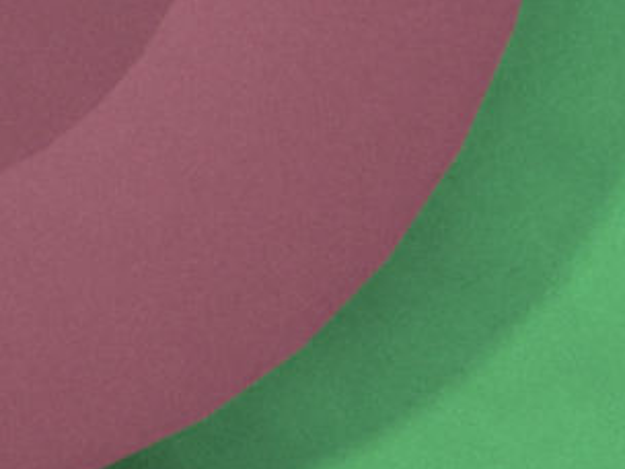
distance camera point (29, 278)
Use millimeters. approx. 160 mm
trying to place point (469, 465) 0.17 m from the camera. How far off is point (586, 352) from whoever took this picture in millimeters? approx. 169 mm
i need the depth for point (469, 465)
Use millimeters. approx. 175 mm
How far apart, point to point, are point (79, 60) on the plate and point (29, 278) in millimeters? approx. 32 mm
